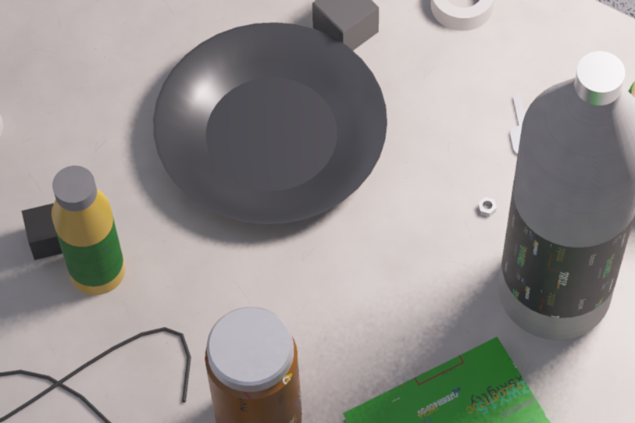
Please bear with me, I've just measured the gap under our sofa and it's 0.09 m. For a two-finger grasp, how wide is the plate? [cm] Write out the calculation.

Depth ≈ 151.9 cm
Edges: (153, 122), (387, 122)
Size in pixels = 387 - 153 = 234 px
Focal length ≈ 1930 px
Actual size = depth × size in pixels / focal length = 151.9 × 234 / 1930 = 18.4 cm
